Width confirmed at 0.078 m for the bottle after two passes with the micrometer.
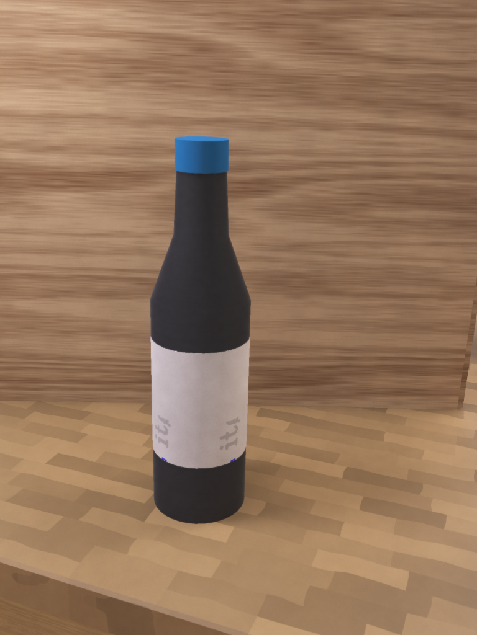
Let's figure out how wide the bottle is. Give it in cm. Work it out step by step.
Actual span ≈ 7.8 cm (your figure)
Answer: 7.8 cm
